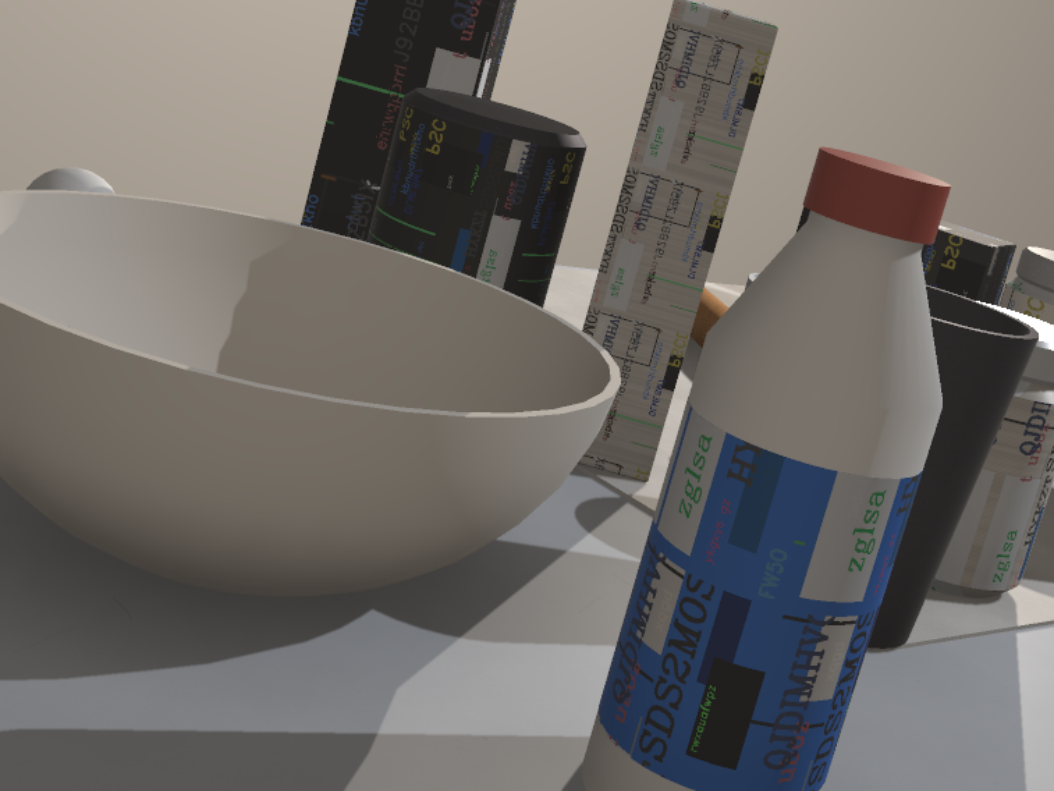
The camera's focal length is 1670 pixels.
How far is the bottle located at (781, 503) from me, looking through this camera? roughly 350 millimetres
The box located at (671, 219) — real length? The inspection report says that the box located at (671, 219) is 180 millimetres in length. 180 millimetres
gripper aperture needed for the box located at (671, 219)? roughly 39 millimetres
